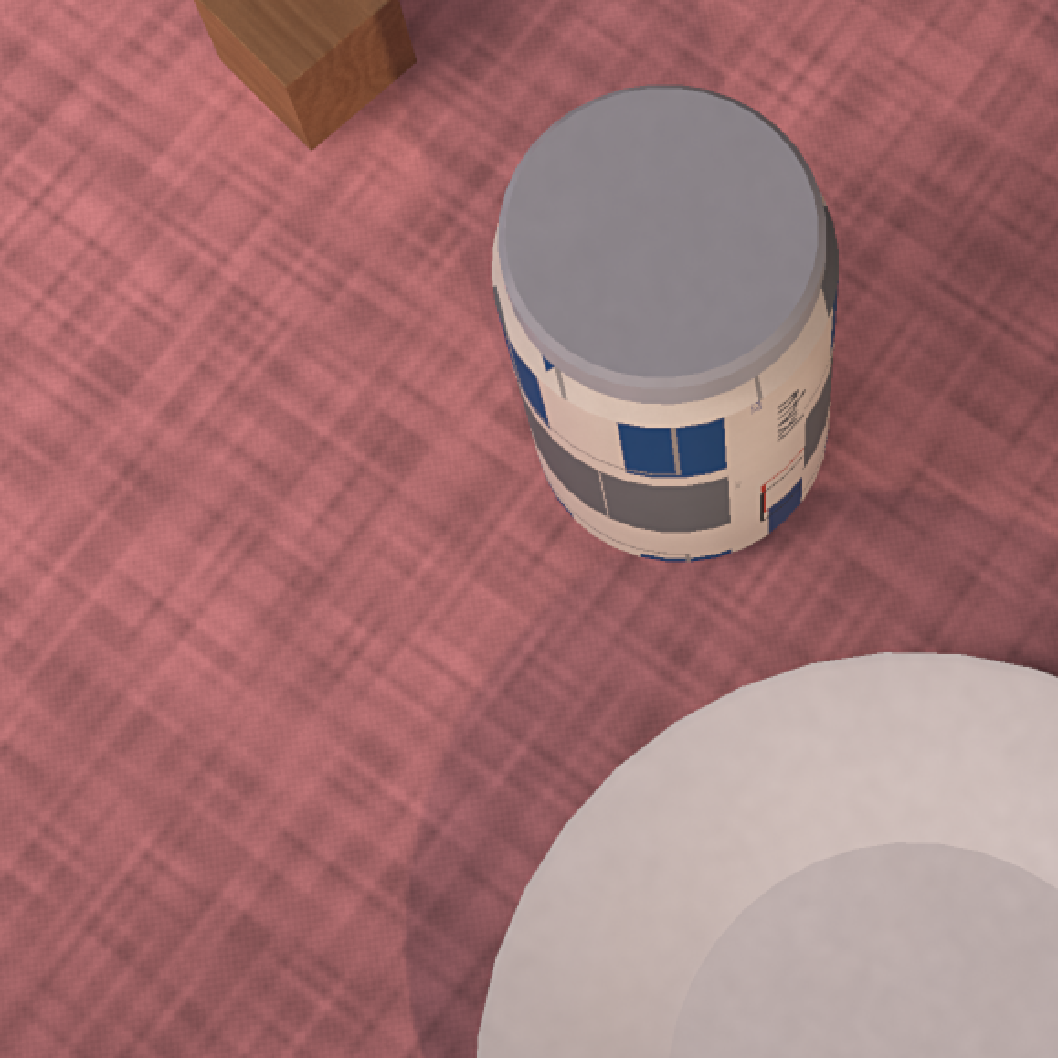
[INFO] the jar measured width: 3.2 inches
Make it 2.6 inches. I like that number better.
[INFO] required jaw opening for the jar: 3.2 inches
